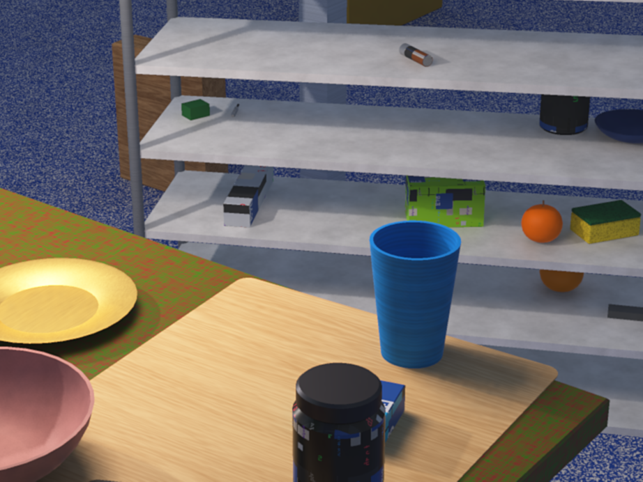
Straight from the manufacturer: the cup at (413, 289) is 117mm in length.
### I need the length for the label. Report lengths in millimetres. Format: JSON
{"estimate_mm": 117}

